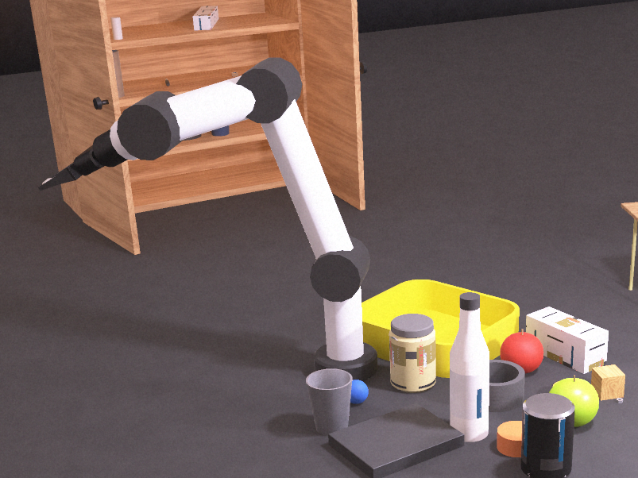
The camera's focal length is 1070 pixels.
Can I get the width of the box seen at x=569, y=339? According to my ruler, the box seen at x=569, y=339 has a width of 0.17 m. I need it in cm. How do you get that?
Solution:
Physical size = 17.0 cm (as stated)
Answer: 17.0 cm
